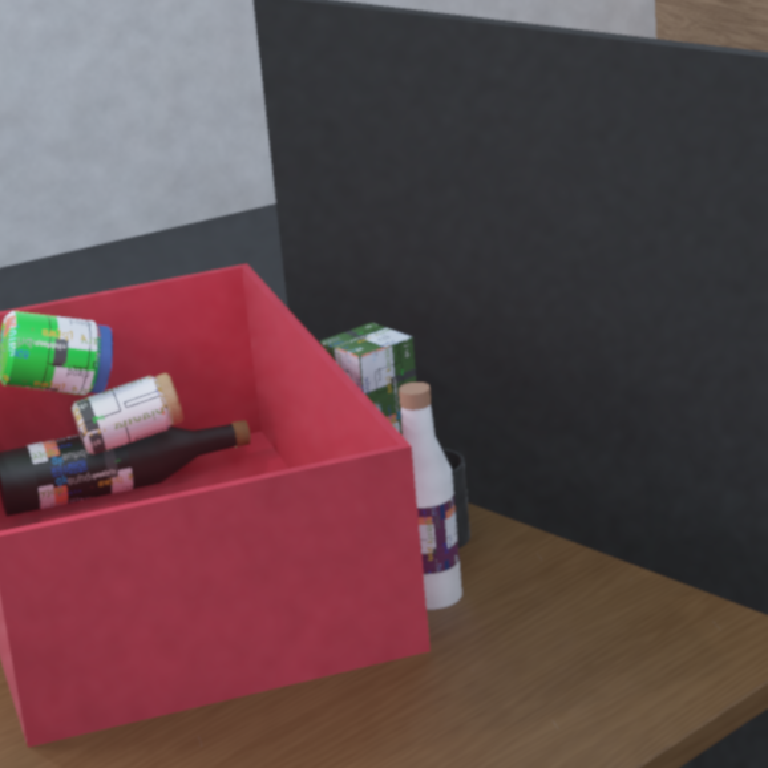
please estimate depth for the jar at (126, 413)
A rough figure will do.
225 cm
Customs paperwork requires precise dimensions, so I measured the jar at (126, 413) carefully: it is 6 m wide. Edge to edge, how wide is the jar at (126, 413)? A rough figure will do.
6 m can't be right. It looks like about 6 cm.
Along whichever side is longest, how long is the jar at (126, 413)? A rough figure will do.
12 cm
